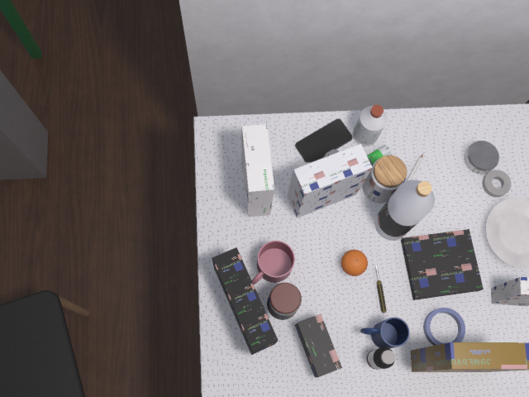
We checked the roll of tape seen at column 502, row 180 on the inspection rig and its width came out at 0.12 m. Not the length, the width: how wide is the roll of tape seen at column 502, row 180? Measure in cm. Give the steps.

Physical size ≈ 12.0 cm (your figure)
So the width is 12.0 cm.
